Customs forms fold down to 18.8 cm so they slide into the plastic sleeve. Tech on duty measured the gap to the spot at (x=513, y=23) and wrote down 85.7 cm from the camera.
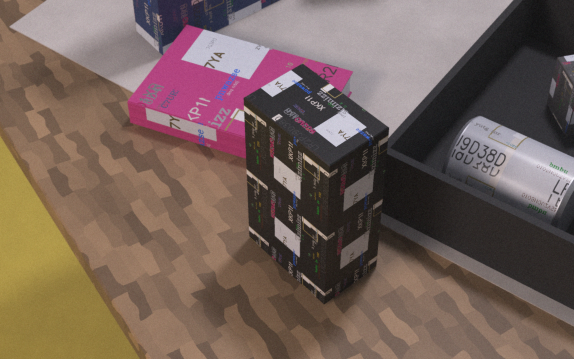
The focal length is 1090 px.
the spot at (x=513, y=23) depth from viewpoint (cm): 85.7
